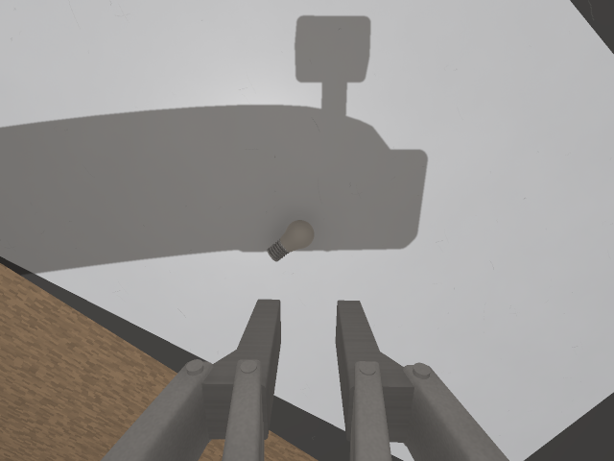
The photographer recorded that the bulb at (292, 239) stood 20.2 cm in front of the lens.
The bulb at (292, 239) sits 20.2 cm from the camera.
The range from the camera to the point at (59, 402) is 130.2 cm.
